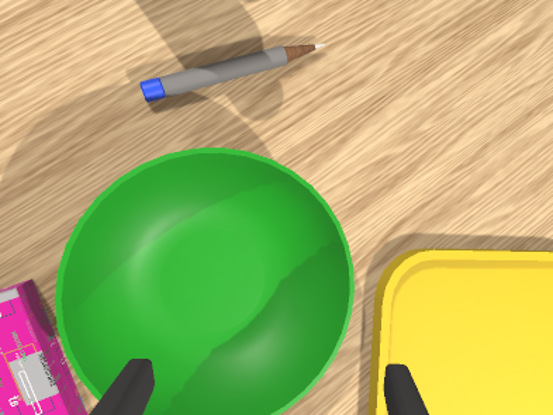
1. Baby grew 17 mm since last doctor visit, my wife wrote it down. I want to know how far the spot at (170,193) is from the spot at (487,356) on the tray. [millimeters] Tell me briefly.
Somewhere around 269 mm.
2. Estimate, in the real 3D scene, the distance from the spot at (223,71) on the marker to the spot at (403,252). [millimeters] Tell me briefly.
Looks like 177 mm.
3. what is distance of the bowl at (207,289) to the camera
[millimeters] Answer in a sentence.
That's 278 mm.
